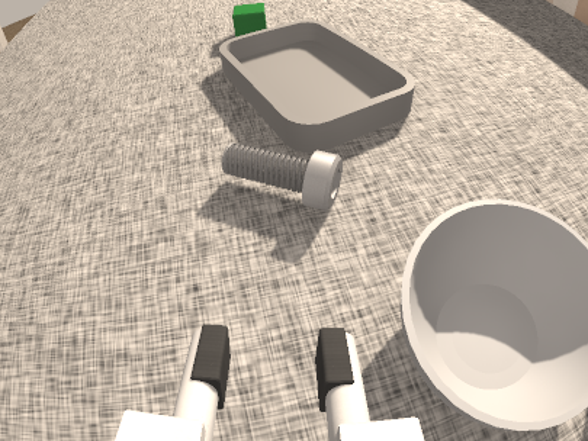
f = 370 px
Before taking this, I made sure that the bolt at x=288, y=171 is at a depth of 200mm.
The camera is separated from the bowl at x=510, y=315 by 158mm.
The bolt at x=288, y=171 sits 200mm from the camera.
